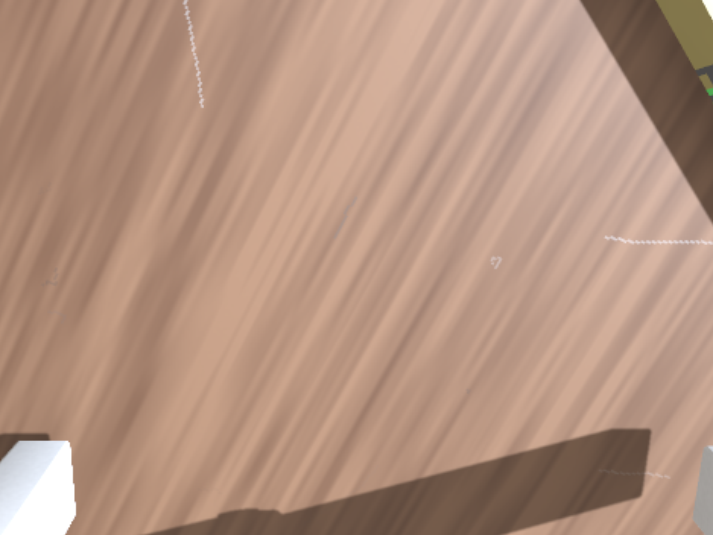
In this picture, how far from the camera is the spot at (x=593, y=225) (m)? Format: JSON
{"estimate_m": 0.107}

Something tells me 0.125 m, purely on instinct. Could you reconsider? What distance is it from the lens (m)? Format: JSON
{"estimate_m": 0.107}

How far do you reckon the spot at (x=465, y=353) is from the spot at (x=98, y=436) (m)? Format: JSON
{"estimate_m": 0.058}

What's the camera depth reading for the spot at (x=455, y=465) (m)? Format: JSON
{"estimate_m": 0.116}

